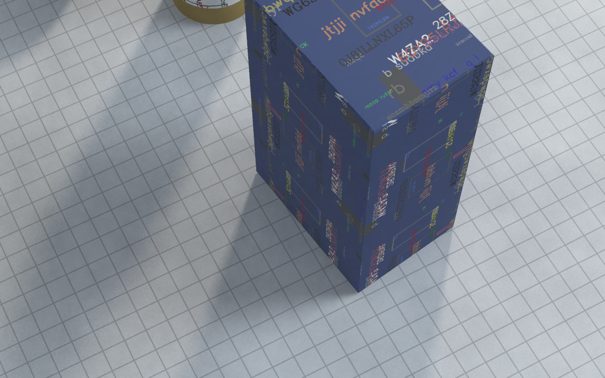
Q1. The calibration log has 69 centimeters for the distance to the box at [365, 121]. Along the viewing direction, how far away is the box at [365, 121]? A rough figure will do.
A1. 69 centimeters

